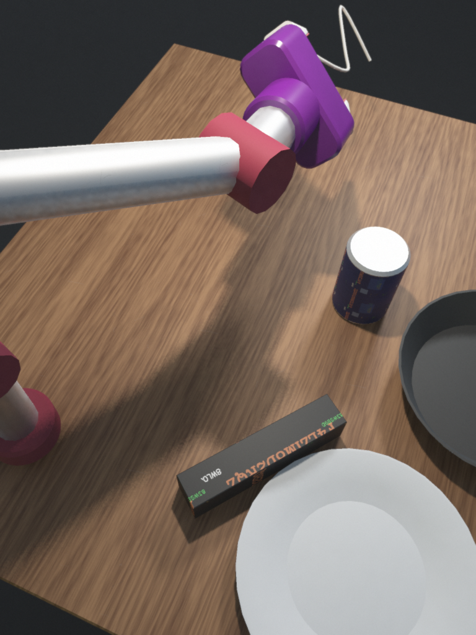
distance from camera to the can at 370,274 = 62.7 centimetres
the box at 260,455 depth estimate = 57.7 centimetres
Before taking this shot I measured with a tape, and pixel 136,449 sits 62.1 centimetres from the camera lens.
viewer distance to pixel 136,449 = 62.1 centimetres
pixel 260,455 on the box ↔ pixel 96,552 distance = 19.2 centimetres
